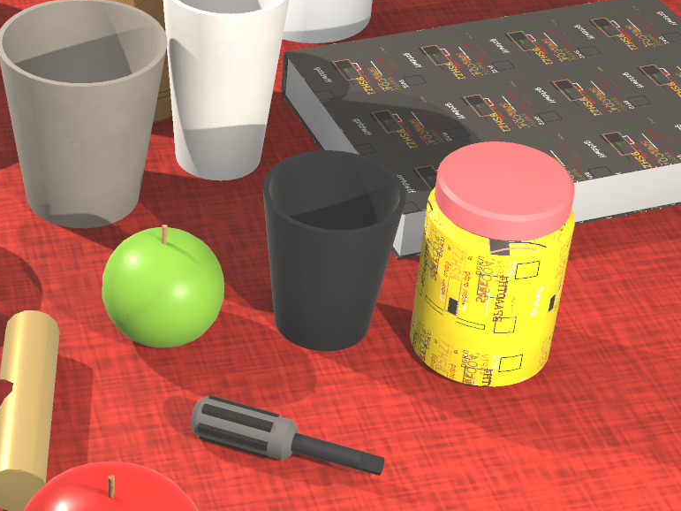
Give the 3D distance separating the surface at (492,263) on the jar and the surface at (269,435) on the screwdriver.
13 centimetres
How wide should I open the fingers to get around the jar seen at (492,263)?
6.8 centimetres
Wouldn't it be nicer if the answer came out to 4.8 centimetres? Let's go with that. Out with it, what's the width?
6.8 centimetres
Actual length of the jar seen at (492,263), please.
11.9 centimetres
